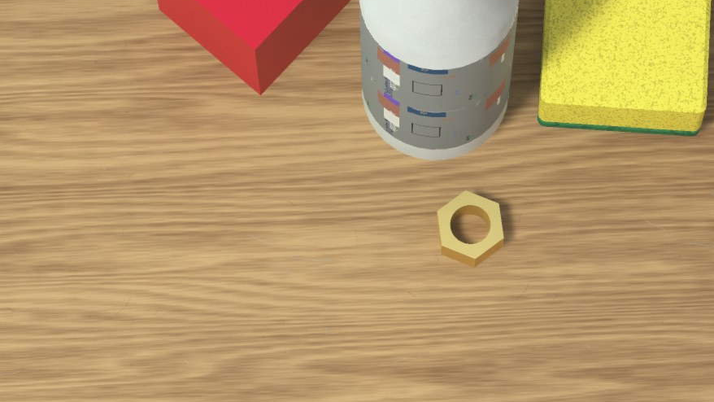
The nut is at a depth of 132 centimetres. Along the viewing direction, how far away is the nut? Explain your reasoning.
Depth = 132.0 cm (from the question)
No estimate is needed, so the answer is 132.0 cm.
